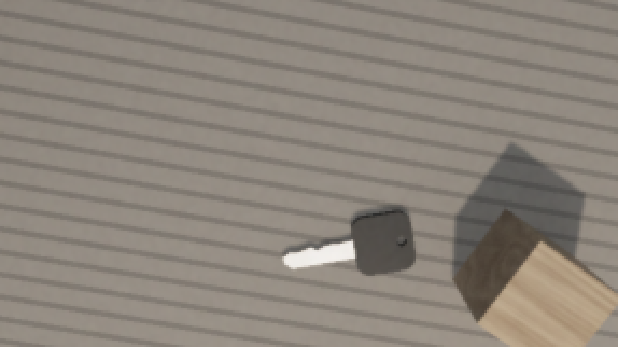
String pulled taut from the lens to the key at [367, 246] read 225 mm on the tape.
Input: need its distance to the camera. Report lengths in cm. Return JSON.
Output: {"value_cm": 22.5}
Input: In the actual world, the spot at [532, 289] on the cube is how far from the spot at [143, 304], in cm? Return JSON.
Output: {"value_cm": 14.6}
